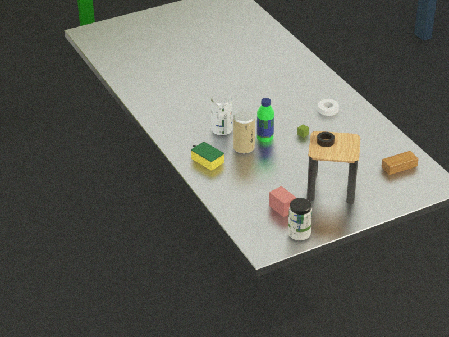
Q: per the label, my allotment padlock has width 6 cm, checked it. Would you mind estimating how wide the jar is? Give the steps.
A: Depth ≈ 292.8 cm
Opposite edges: (288, 218), (310, 219)
Span in pixels = √((310 - 288)² + (219 - 218)²) = 22 px
Focal length ≈ 1060 px
True span = depth × span in pixels / focal length = 292.8 × 22 / 1060 = 6.1 cm
